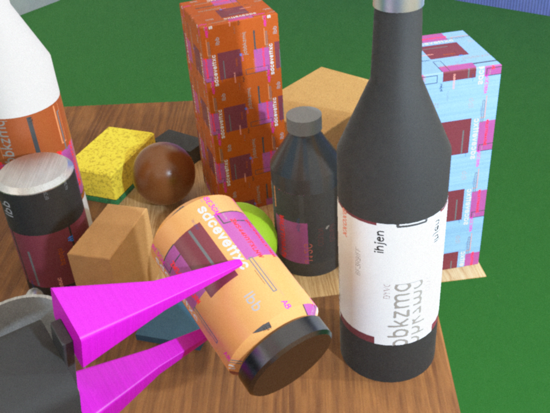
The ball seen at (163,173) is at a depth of 74 centimeters.
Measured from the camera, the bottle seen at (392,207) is 47 centimeters away.
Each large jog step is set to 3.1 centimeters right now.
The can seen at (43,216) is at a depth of 61 centimeters.
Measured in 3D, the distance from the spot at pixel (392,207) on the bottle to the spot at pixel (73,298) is 21 centimeters.
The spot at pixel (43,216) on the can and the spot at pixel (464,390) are 135 centimeters apart.
